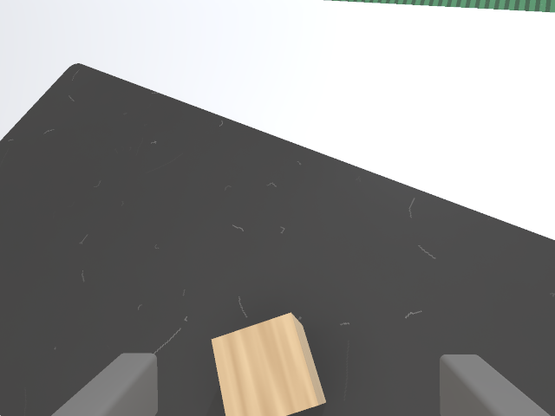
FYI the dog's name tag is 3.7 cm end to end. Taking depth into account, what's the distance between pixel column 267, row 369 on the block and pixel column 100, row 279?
14.7 cm
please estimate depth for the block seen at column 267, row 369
17.2 cm
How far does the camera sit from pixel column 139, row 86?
33.4 cm
